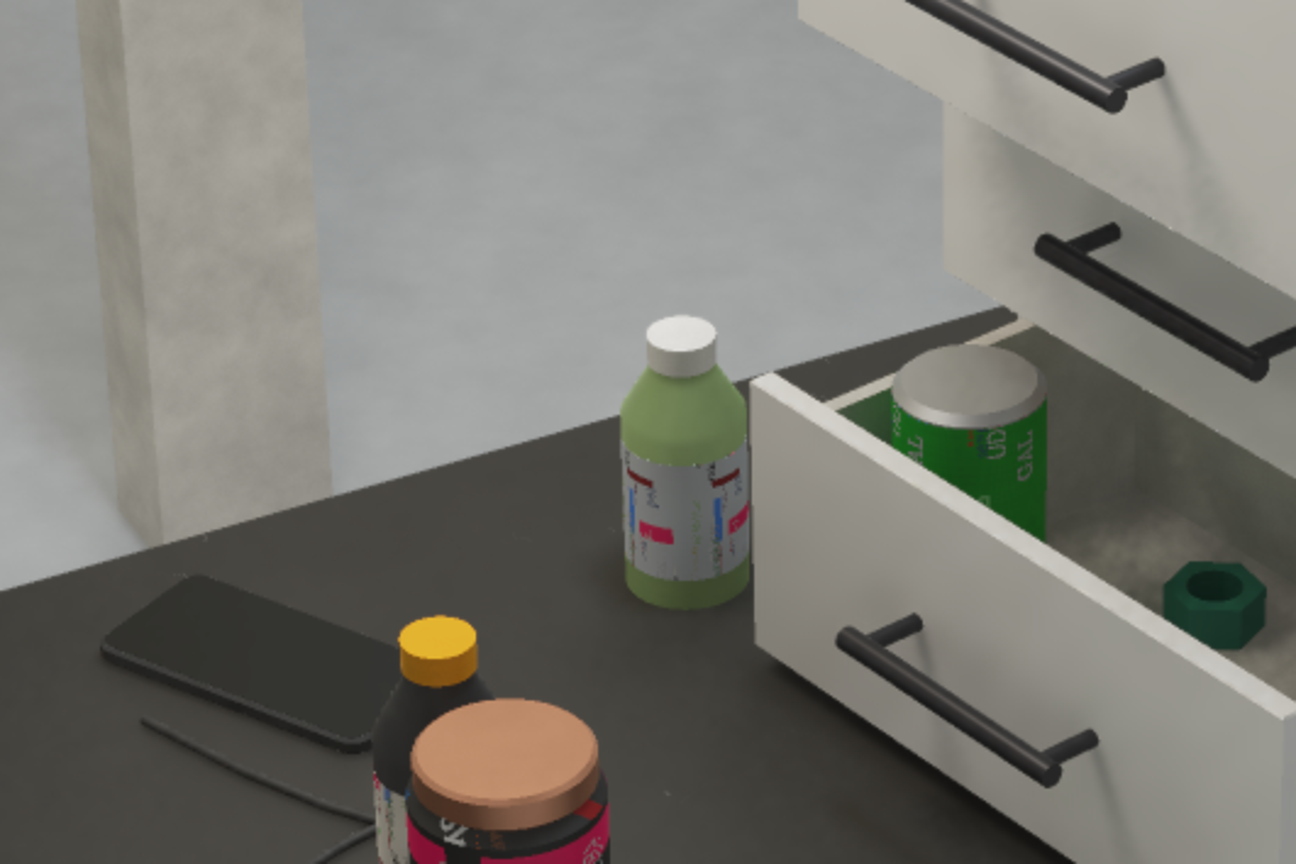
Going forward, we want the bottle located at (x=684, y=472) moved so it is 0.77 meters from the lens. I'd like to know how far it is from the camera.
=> Approximately 2.54 meters
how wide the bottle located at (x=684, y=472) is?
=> Approximately 0.05 meters
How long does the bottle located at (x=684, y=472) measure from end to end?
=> Approximately 0.13 meters
